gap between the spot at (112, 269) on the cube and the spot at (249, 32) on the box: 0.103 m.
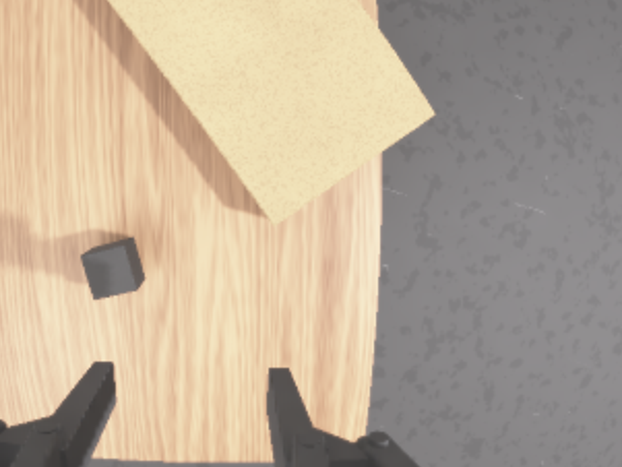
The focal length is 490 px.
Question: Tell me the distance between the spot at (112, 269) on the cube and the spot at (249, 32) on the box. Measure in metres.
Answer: 0.103

